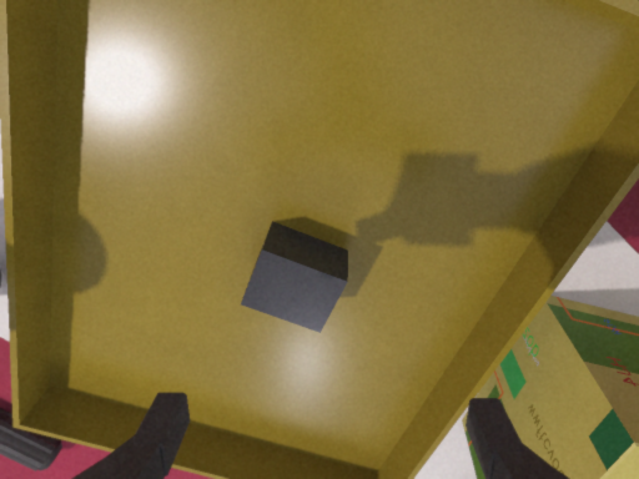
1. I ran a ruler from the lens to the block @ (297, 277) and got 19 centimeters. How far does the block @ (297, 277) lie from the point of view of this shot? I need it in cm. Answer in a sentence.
The depth of the block @ (297, 277) is 19 centimeters.
